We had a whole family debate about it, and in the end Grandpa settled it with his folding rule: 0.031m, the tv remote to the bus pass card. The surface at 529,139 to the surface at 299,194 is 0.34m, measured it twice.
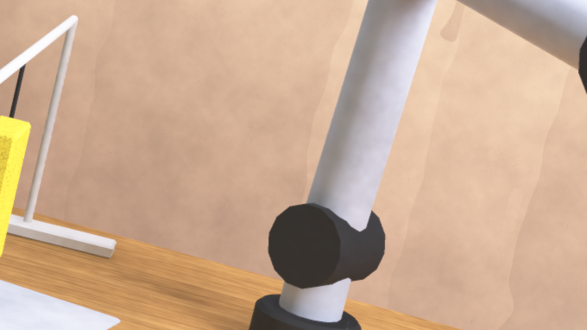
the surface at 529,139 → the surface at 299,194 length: 0.34m
